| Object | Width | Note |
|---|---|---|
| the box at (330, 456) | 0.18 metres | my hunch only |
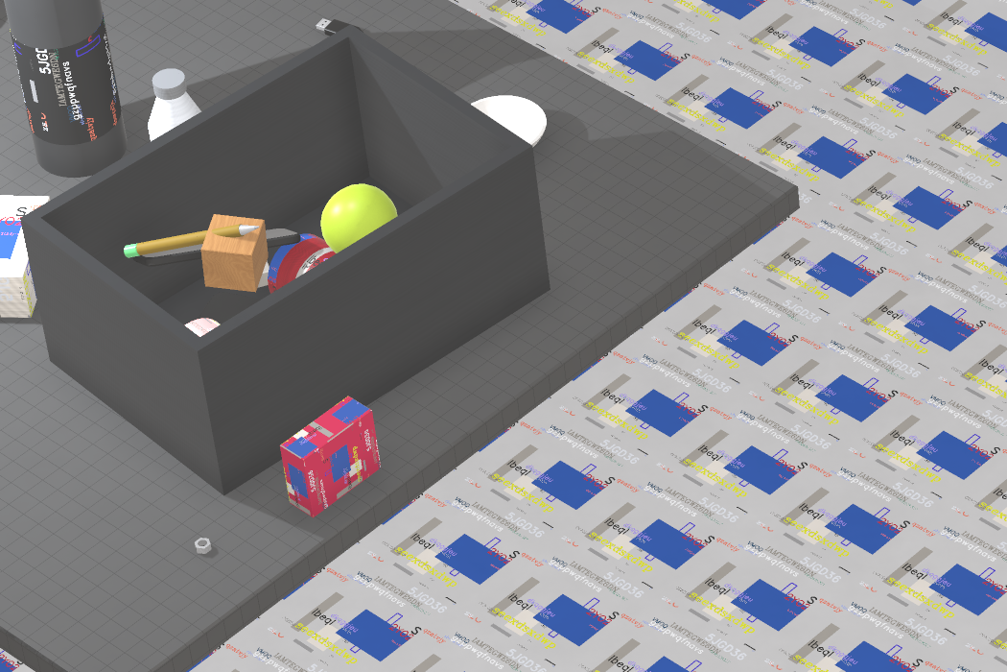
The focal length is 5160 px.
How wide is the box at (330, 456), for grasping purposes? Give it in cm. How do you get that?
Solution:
Distance ≈ 450.9 cm
Endpoints: (287, 488), (373, 425)
Span in pixels = sqrt((373 - 287)^2 + (488 - 425)^2) = 107 px
Real span = distance * span in pixels / focal length = 450.9 * 107 / 5160 = 9.4 cm
